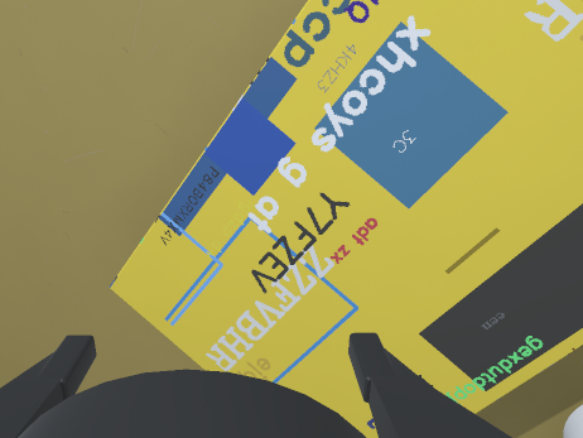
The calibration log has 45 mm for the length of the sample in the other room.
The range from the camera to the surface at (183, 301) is 199 mm.
